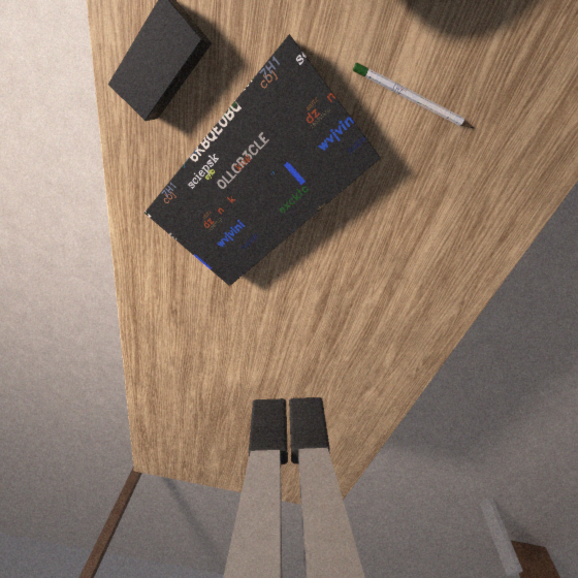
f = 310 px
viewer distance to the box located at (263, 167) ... 31.7 centimeters
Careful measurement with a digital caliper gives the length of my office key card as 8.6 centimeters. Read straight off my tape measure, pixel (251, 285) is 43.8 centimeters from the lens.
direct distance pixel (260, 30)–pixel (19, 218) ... 142 centimeters
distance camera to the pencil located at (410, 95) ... 29.6 centimeters
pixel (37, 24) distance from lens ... 89.3 centimeters
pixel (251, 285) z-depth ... 43.8 centimeters
